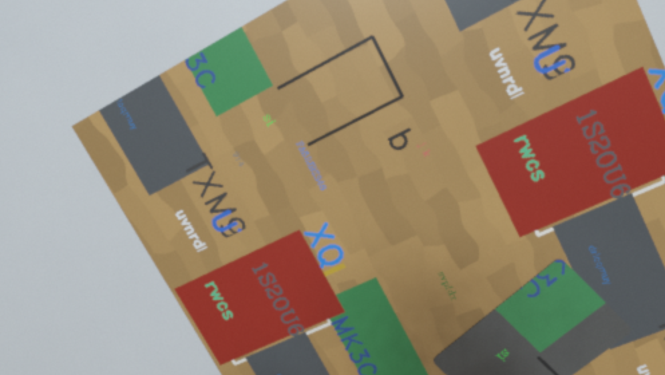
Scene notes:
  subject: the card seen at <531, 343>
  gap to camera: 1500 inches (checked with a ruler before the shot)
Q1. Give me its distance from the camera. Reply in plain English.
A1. It looks closer to 12 inches, so I'd double-check that 1500 inches.

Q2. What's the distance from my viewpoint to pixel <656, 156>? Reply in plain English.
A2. About 10.8 inches.

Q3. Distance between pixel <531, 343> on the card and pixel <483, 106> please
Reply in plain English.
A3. The distance is about 5 inches.

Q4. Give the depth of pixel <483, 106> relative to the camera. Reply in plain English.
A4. Maybe 10.9 inches.

